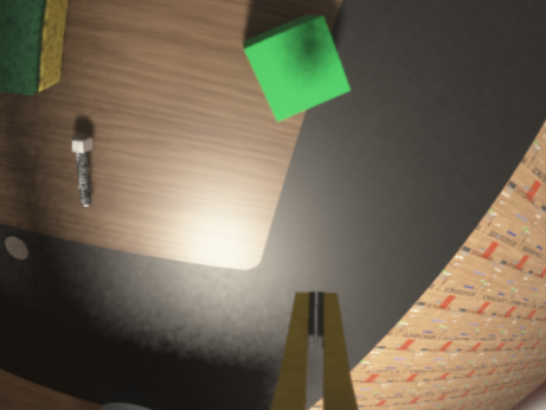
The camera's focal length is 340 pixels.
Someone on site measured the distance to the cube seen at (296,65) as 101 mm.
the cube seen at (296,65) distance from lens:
101 mm.
